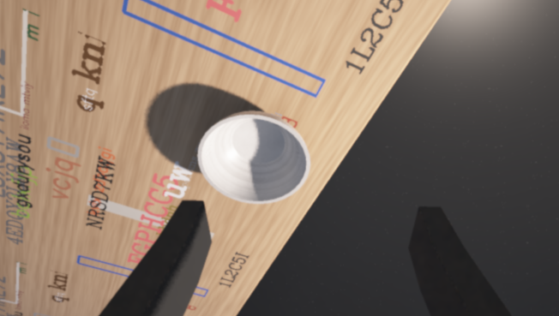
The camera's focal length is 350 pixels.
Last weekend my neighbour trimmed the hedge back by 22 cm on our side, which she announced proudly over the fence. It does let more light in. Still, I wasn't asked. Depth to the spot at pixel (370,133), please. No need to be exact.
115 cm
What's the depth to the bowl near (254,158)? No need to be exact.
31 cm
